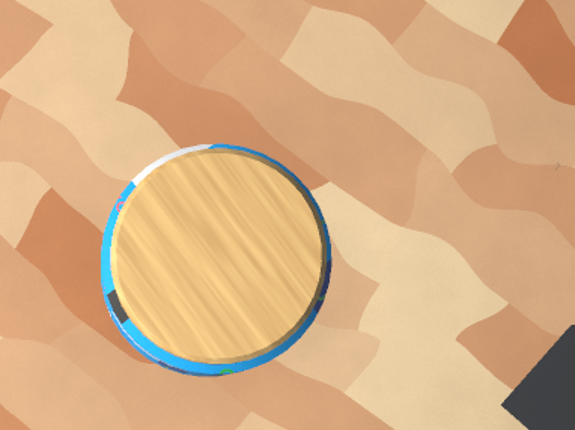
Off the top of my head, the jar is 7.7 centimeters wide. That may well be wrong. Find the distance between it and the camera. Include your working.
Real size ≈ 8.4 cm
Endpoints: (101, 260), (330, 260)
Size in pixels = 330 − 101 = 229 px
Focal length ≈ 2660 px
Depth = focal length × real size / size in pixels = 2660 × 8.4 / 229 = 97.6 cm
